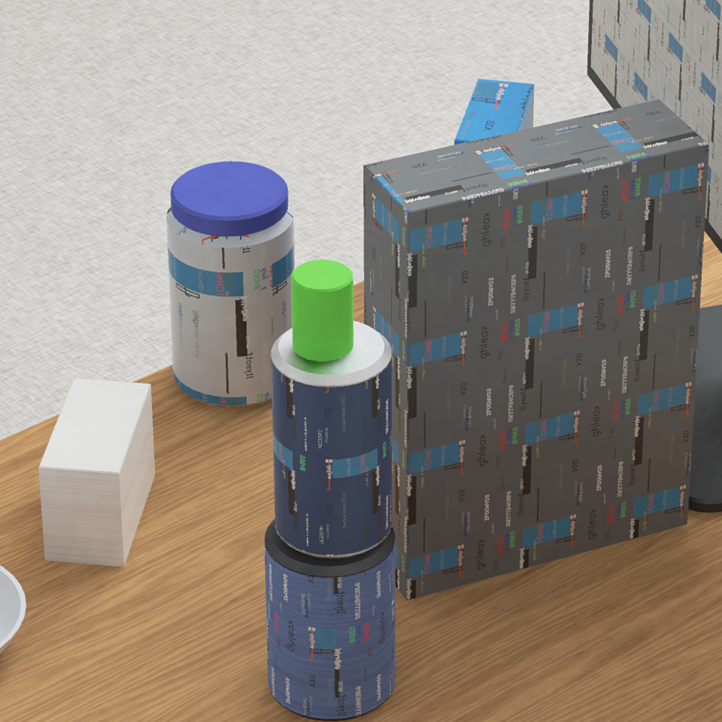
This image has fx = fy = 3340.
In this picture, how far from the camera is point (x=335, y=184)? Approximately 3.78 m.
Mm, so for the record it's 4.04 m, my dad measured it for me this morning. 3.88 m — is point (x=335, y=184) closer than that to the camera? Nope.
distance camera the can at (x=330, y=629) Approximately 2.01 m.
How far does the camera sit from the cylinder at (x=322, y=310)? Approximately 1.91 m.
